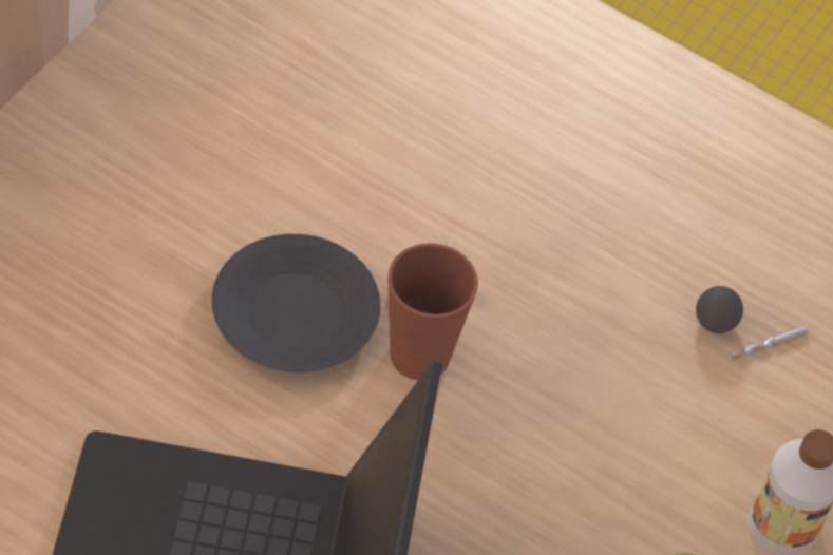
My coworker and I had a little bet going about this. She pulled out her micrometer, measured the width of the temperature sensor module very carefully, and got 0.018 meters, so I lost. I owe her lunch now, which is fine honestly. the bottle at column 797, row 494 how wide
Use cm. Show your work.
Depth ~ 182.5 cm
Opposite edges: (766, 475), (831, 507)
Size in pixels = sqrt((831 - 766)**2 + (507 - 475)**2) = 72 px
Focal length ~ 2230 px
Physical size = depth * size in pixels / focal length = 182.5 * 72 / 2230 = 5.9 cm
